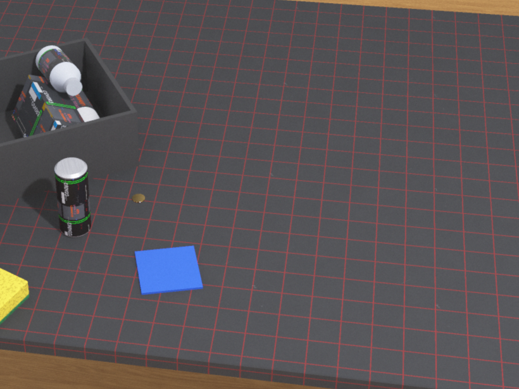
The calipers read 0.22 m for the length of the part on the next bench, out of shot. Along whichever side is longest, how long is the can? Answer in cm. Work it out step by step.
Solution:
Depth ≈ 199.5 cm
Edge pixels: (69, 157), (77, 237)
Span in the image = √((77 - 69)² + (237 - 157)²) = 80 px
Focal length ≈ 1220 px
Actual span = depth · span in the image / focal length = 199.5 · 80 / 1220 = 13.1 cm
